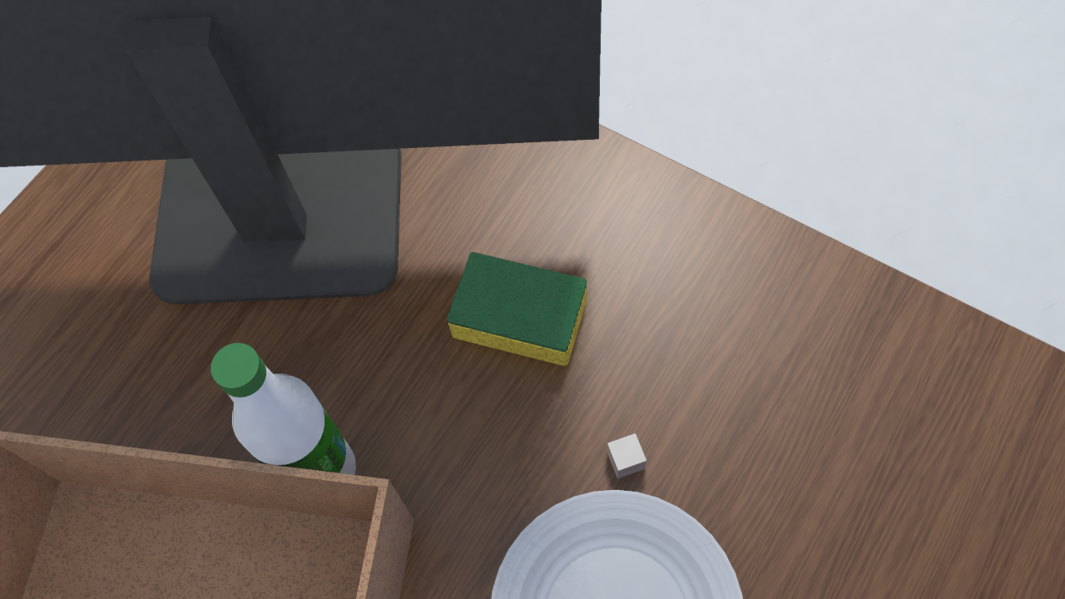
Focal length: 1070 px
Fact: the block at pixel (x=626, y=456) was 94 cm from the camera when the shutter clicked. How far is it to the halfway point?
47 cm

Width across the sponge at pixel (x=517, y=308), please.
approximately 8.3 cm

